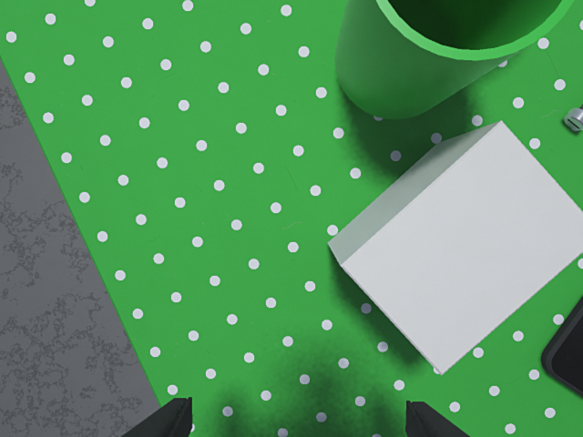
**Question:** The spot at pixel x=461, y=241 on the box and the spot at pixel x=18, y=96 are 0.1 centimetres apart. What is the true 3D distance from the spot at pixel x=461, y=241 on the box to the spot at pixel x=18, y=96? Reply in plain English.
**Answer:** It looks closer to 23.7 centimetres, so I'd double-check that 0.1 centimetres.

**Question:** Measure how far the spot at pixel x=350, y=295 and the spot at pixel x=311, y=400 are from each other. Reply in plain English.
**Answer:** 6.3 centimetres or so.

